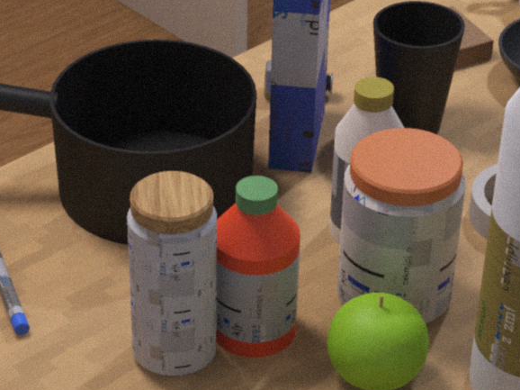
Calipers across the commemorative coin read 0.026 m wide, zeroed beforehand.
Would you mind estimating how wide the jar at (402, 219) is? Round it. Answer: 0.1 m
